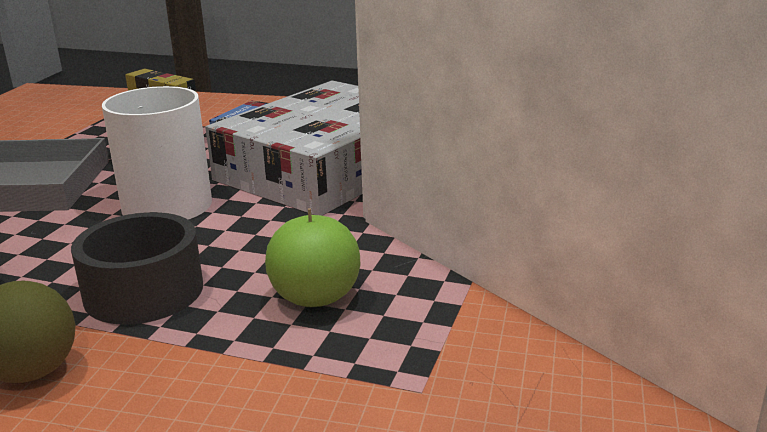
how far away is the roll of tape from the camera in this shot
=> Approx. 57 centimeters
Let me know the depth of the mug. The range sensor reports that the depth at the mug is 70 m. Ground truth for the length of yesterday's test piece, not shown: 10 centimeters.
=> Roughly 70.2 centimeters. The 70 m figure must have the wrong number or unit.
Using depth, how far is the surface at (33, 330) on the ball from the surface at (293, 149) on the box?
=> Approx. 30.6 centimeters
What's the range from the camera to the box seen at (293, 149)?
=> Approx. 73.2 centimeters
